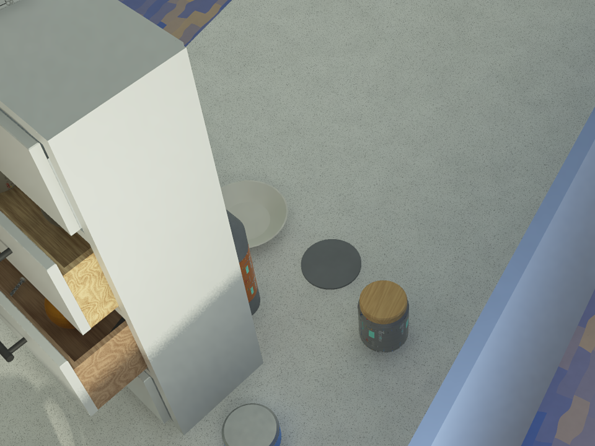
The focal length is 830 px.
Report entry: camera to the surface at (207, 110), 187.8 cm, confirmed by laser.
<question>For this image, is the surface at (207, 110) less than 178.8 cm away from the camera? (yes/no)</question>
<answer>no</answer>
